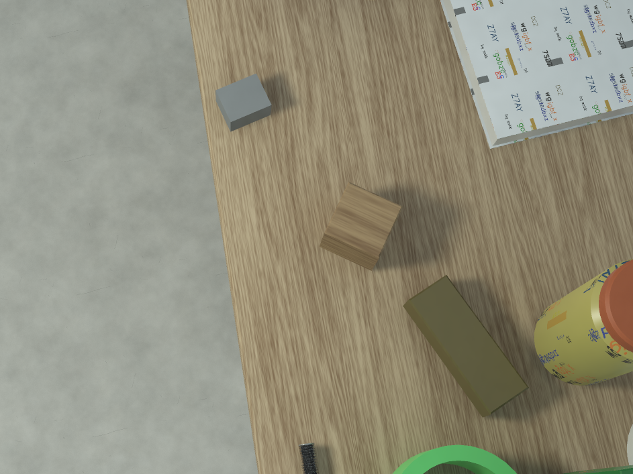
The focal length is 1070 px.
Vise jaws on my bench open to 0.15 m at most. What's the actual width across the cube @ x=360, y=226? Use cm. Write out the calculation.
Depth ≈ 76.8 cm
Opposite edges: (333, 213), (387, 238)
Apparent size = sqrt((387 - 333)^2 + (238 - 213)^2) = 60 px
True size = depth * apparent size / focal length = 76.8 * 60 / 1070 = 4.3 cm
